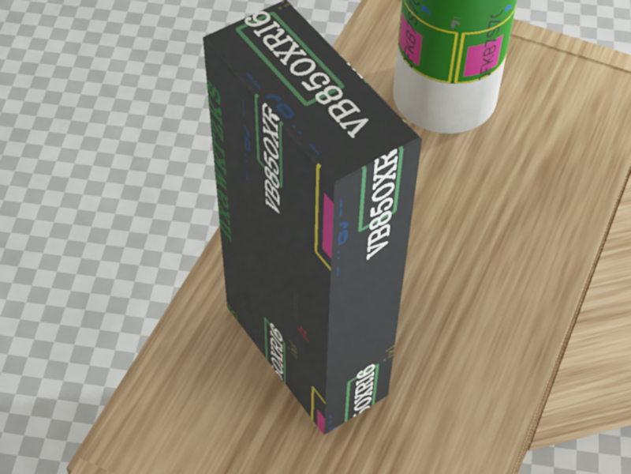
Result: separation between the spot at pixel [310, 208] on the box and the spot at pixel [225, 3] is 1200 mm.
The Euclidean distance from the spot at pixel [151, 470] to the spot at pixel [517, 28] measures 393 mm.
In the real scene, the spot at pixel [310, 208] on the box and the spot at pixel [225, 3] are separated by 1200 mm, point to point.
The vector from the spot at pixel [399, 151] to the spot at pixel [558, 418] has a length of 780 mm.
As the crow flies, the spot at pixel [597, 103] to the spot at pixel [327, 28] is 886 mm.
